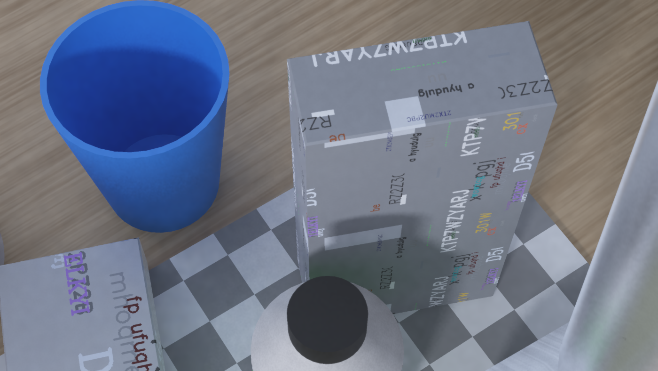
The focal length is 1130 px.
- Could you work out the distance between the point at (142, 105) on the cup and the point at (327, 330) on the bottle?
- 0.21 m.
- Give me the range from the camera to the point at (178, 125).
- 0.587 m.
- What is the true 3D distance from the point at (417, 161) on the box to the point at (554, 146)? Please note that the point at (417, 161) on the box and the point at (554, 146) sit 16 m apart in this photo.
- 16 m can't be right. It looks like about 0.201 m.
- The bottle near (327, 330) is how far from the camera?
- 0.411 m.
